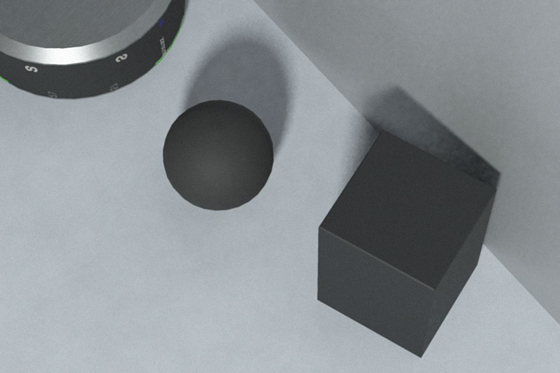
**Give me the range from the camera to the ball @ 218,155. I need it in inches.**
21in

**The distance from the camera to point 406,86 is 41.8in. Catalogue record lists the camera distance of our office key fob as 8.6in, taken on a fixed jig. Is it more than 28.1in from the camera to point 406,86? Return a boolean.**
True

